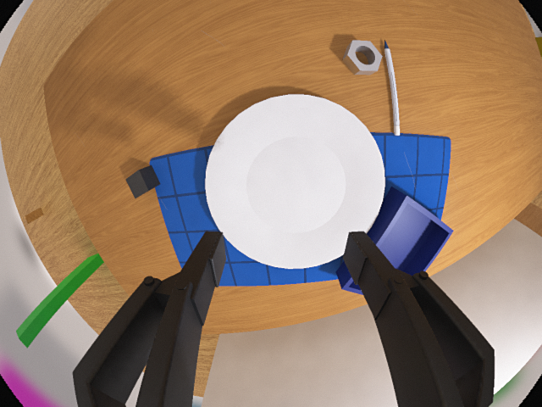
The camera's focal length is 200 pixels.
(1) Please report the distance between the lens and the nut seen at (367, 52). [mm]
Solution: 165
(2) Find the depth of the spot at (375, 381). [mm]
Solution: 306
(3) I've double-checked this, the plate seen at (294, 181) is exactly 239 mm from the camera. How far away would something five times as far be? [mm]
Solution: 1195
